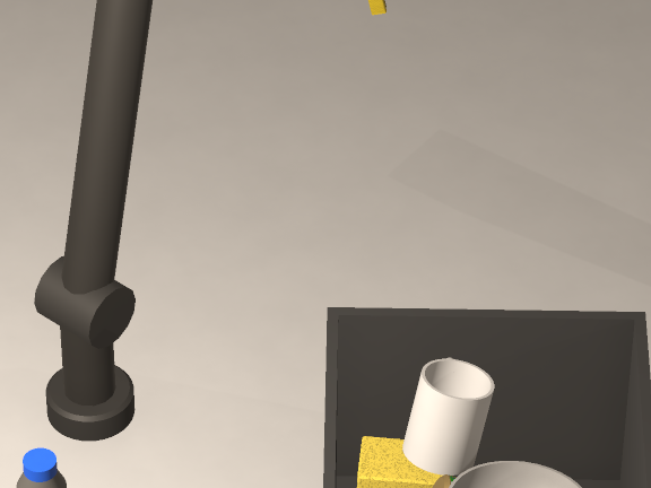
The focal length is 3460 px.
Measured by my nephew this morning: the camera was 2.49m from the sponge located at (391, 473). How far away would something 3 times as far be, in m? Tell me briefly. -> That would be 7.47m.
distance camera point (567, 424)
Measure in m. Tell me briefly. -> The camera is 2.56m from point (567, 424).
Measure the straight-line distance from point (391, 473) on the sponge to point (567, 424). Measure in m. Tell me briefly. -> It comes to 0.15m.
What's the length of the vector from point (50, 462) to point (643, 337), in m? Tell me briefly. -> I get 0.44m.
